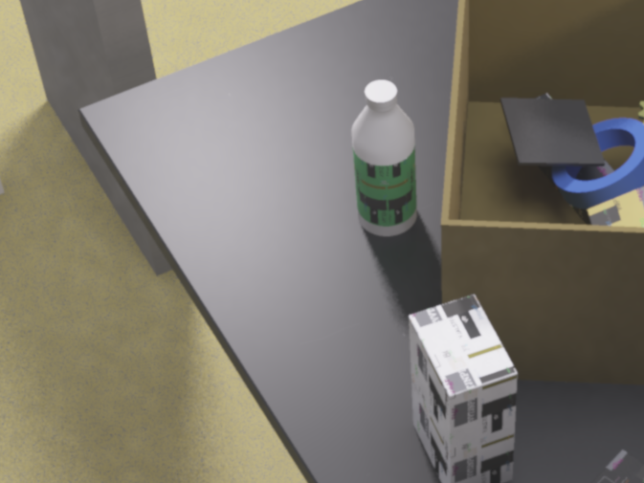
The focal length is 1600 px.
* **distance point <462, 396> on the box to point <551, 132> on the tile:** 0.39 meters
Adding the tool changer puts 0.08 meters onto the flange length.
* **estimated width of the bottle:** 0.06 meters
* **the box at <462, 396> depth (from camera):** 1.33 meters
